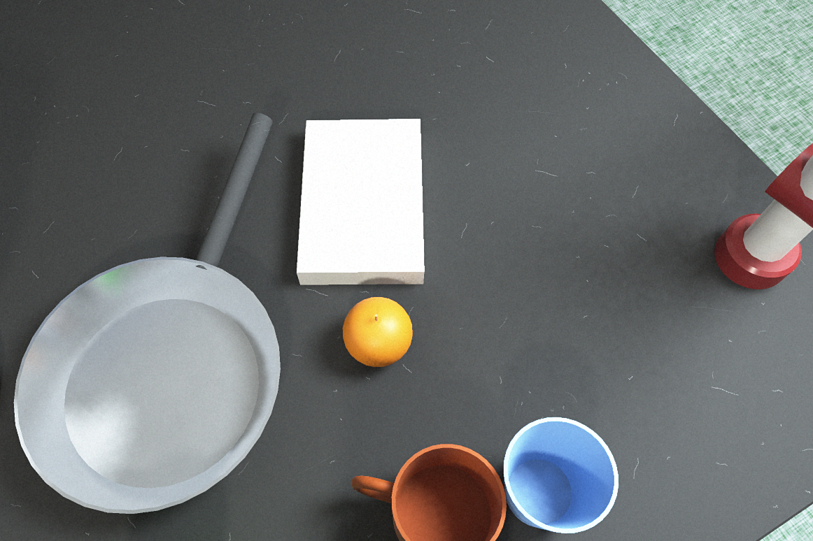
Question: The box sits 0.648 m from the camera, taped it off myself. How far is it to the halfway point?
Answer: 0.324 m

